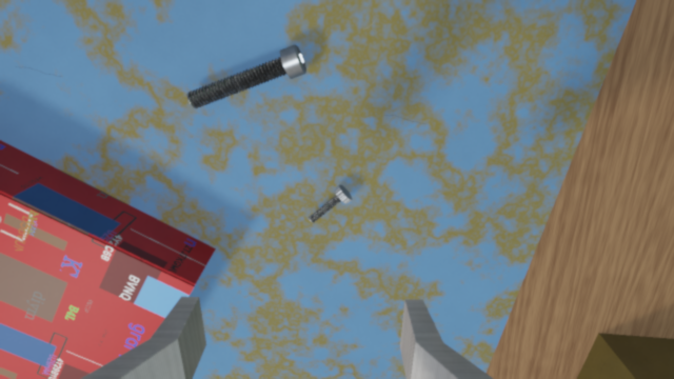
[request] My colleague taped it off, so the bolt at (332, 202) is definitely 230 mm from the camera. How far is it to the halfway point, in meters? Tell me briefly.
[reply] It works out to 0.115 metres.
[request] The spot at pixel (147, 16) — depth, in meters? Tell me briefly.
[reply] 0.197 metres.
